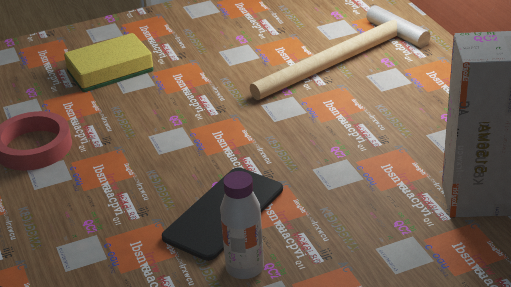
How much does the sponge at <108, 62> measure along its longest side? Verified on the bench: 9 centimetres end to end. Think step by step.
Physical size = 9.0 cm (given)
Answer: 9.0 cm
